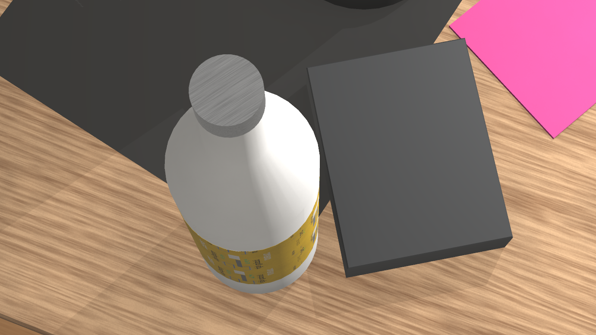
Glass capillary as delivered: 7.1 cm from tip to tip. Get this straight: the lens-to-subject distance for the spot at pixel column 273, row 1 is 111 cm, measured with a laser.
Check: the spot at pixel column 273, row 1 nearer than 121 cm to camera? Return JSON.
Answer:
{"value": true}
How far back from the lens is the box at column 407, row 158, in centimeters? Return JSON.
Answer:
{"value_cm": 102.4}
